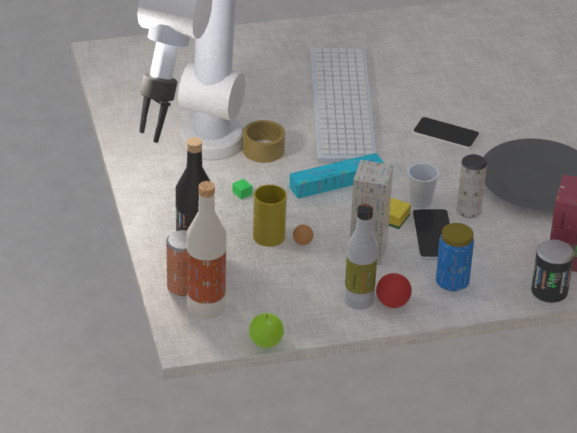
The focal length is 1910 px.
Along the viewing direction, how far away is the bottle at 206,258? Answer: 3.66 m
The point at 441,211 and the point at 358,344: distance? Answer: 0.45 m
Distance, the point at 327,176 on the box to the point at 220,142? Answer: 0.26 m
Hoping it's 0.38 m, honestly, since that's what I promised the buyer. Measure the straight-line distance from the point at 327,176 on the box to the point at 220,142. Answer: 0.26 m
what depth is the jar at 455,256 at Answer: 3.78 m
